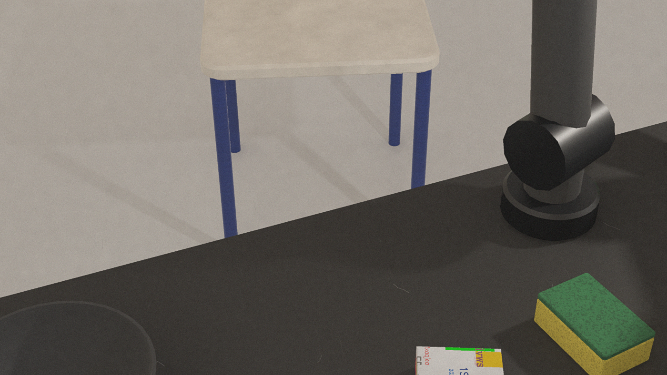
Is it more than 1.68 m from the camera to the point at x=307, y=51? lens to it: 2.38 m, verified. yes
